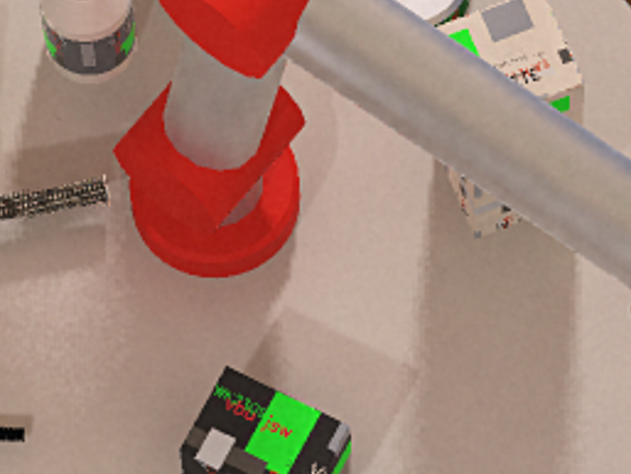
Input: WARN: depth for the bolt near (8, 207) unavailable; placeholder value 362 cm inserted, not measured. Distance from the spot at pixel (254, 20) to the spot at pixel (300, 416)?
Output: 44 cm.
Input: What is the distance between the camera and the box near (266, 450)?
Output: 417 cm.
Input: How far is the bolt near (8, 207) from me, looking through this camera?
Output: 425 cm.
